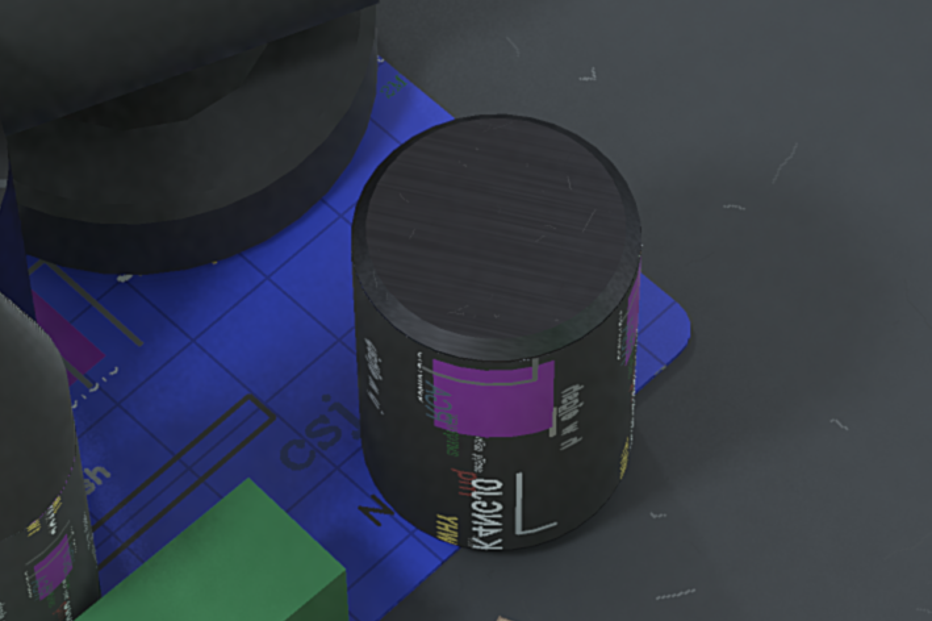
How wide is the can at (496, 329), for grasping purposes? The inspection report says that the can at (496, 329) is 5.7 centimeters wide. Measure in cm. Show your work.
Actual span ≈ 5.7 cm, as given
There's nothing to calculate: the width is 5.7 cm.
